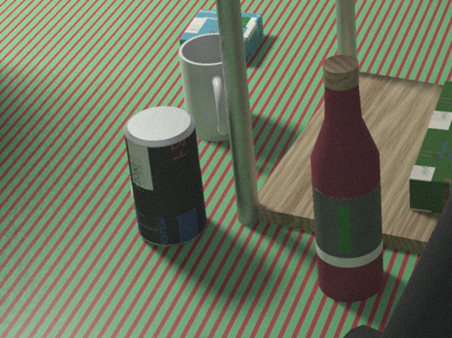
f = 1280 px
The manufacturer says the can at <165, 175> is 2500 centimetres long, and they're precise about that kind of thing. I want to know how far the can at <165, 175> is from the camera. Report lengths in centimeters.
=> 118.1 centimetres
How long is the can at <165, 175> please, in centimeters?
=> I think there's been a mix-up: it looks like 13.4 centimetres, not 2500 centimetres.
